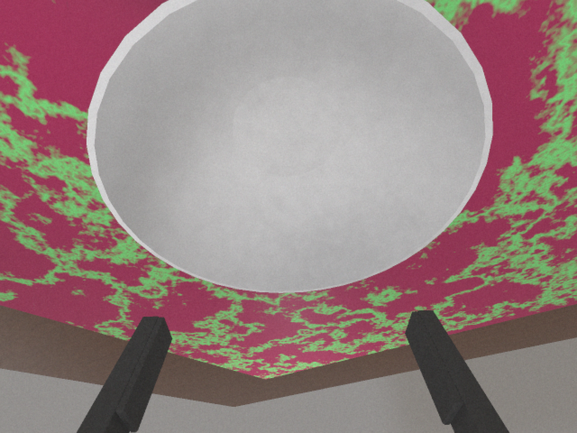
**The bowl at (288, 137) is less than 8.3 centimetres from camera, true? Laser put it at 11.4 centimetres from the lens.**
no

